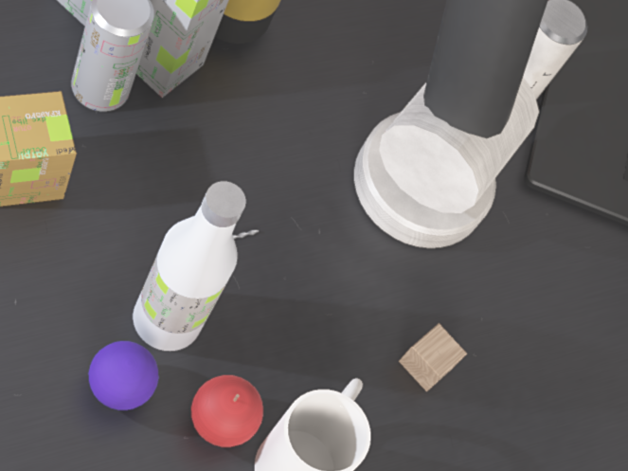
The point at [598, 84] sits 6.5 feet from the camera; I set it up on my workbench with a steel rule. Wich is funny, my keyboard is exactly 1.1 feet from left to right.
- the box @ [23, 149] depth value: 5.3 feet
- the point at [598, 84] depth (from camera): 6.5 feet
